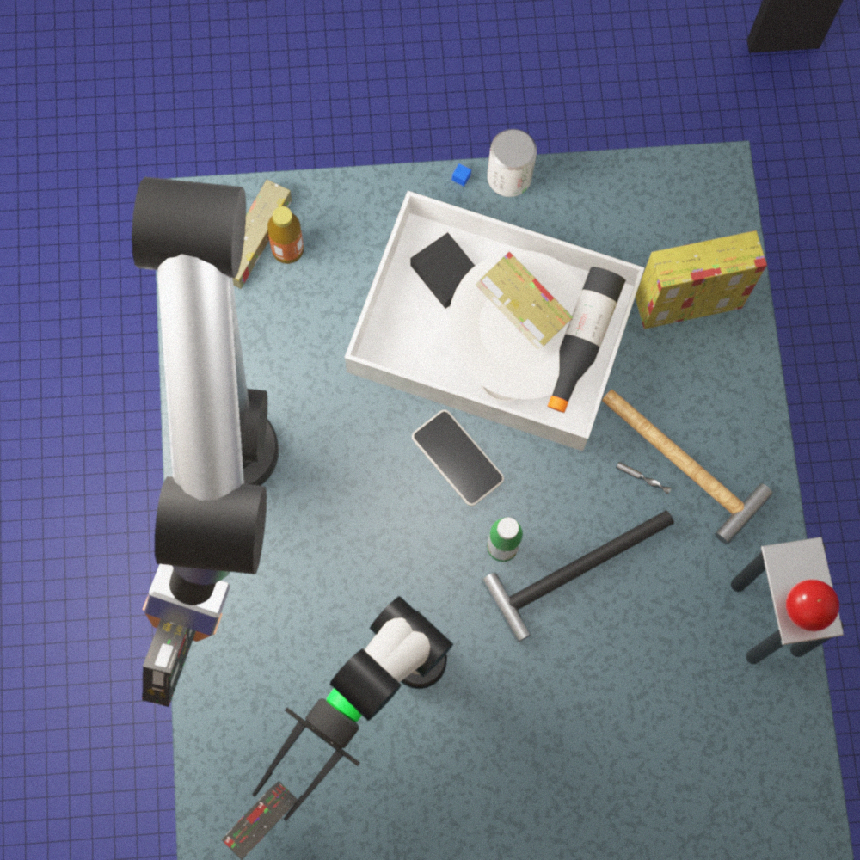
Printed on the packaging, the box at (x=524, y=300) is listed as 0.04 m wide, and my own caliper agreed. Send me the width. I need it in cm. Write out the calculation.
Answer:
Real size = 4.0 cm (from the question)
Answer: 4.0 cm
